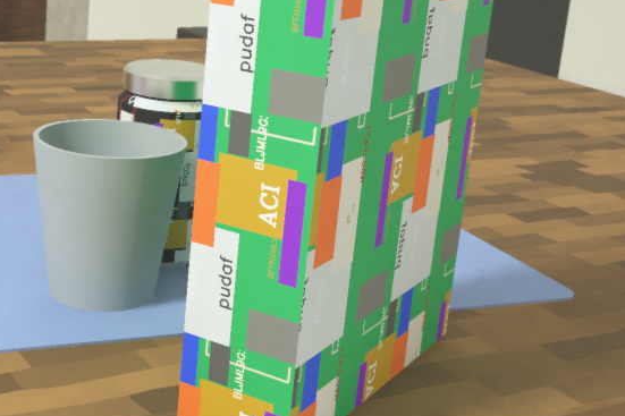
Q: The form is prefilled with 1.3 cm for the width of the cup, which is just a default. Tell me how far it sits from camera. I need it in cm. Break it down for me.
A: True size ≈ 7.0 cm
Edge pixels: (41, 215), (170, 215)
Apparent size = 170 - 41 = 129 px
Focal length ≈ 1170 px
Distance from the camera = focal length × true size / apparent size = 1170 × 7.0 / 129 = 63.5 cm
